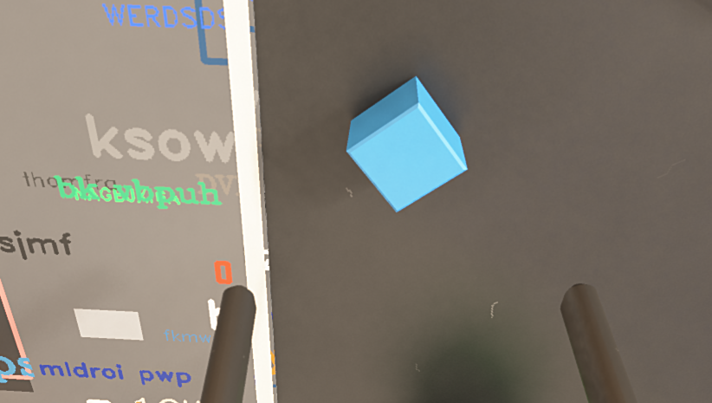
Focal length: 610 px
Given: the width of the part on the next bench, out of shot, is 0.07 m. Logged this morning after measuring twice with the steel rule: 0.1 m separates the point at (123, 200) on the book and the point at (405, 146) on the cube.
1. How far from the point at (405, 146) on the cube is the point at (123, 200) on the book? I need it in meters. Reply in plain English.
In the real scene, the point at (123, 200) on the book and the point at (405, 146) on the cube are separated by 0.1 m, point to point.
